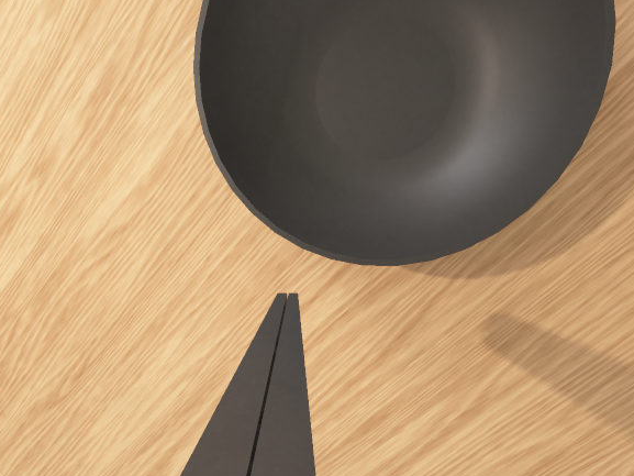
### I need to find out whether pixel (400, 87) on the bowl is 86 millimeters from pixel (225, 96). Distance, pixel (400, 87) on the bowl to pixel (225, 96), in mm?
around 88 millimeters

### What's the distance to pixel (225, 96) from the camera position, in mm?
around 178 millimeters

